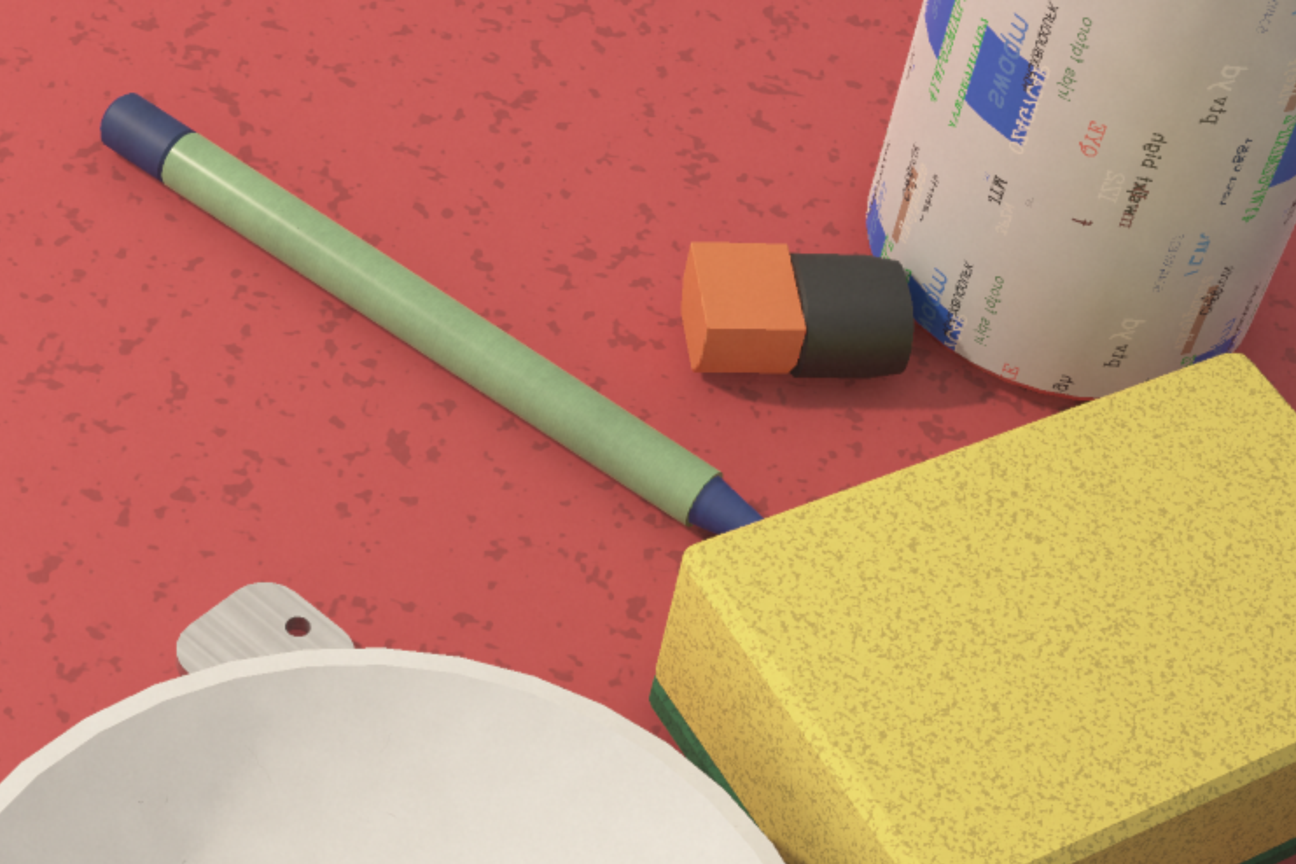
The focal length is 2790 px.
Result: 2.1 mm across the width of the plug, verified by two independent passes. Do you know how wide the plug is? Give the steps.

2.1 mm can't be right, so I'll go by the picture.
Depth ≈ 48.0 cm
Edge pixels: (795, 376), (798, 254)
Span in the image = sqrt((798 - 795)^2 + (376 - 254)^2) = 122 px
Physical span = depth * span in the image / focal length = 48.0 * 122 / 2790 = 2.1 cm
